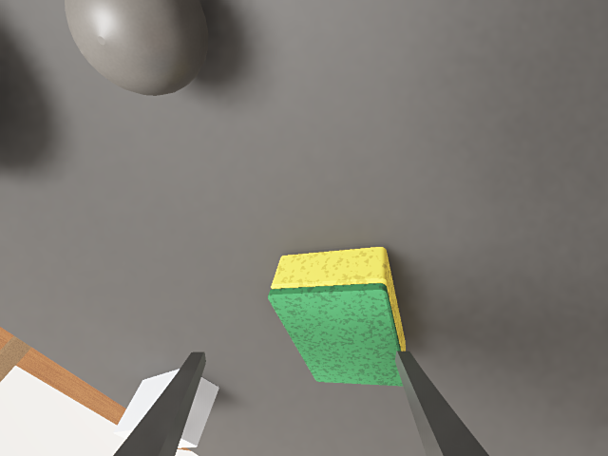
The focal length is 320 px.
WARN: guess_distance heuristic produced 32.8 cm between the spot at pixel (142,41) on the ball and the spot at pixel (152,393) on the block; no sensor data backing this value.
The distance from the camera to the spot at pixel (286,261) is 17.9 cm.
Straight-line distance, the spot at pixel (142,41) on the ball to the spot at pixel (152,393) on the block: 35.2 cm.
